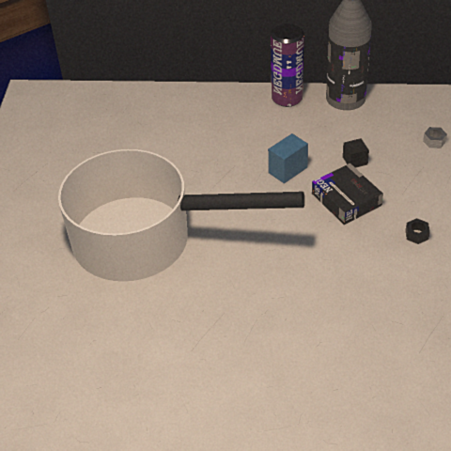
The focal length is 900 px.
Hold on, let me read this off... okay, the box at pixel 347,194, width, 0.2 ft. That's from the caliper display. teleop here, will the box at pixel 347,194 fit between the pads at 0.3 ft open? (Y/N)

Y

